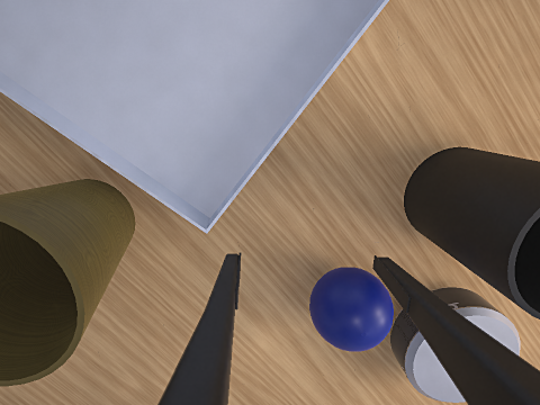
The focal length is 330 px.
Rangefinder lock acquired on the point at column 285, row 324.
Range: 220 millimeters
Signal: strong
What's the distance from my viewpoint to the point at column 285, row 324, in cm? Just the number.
22
